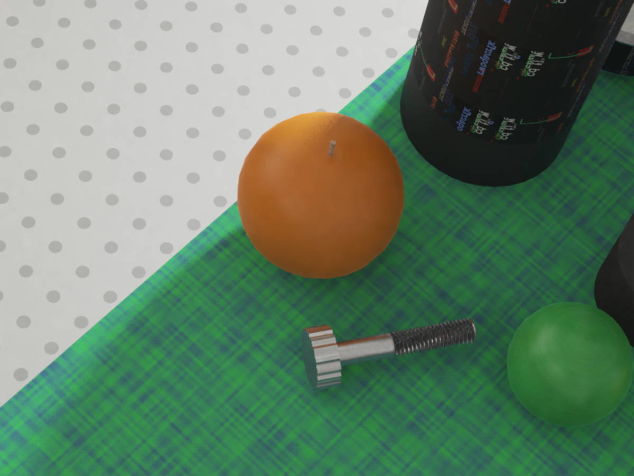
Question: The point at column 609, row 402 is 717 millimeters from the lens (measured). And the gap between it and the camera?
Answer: 717 millimeters.

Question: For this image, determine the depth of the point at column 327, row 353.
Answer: 727 millimeters.

